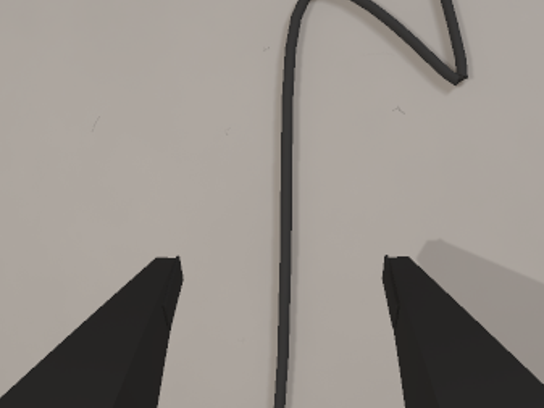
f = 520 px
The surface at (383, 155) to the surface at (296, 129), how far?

44 millimetres

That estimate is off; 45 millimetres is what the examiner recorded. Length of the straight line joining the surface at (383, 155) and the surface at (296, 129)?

45 millimetres

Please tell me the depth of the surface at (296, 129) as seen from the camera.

254 millimetres

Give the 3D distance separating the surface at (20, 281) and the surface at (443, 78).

268 millimetres

